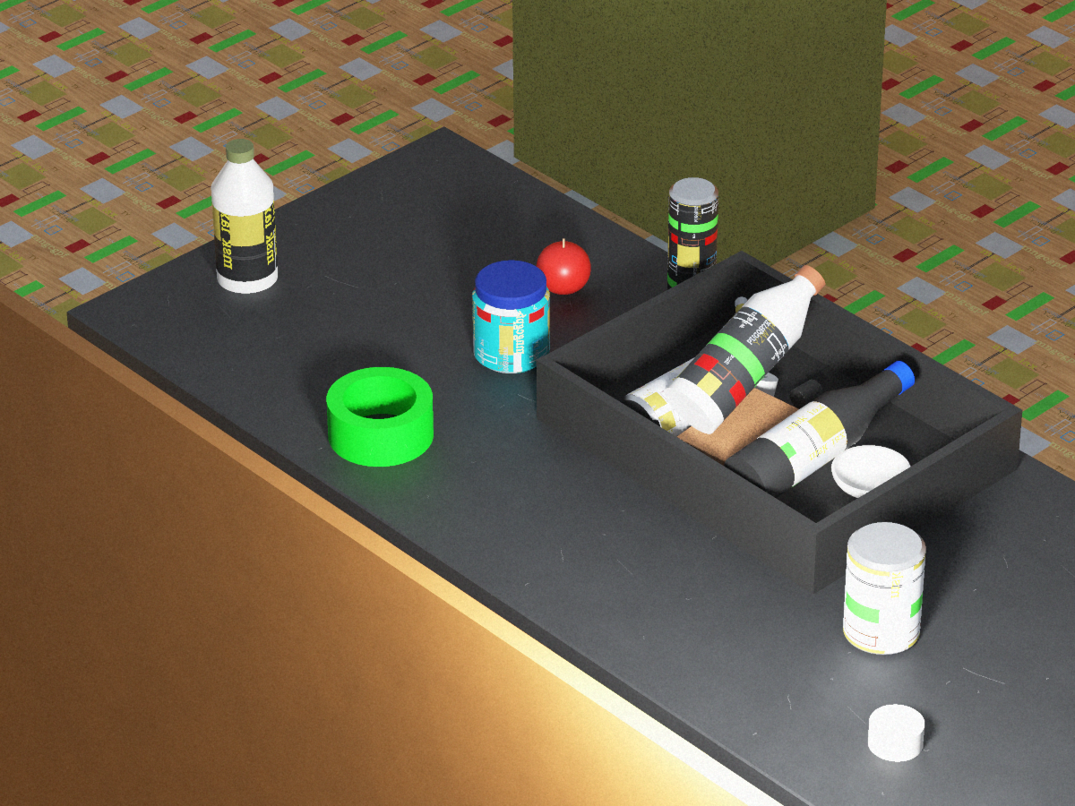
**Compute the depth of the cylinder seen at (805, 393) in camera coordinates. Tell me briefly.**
Roughly 390cm.

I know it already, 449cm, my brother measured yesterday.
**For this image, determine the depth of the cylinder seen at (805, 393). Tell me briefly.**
Depth: 449cm.

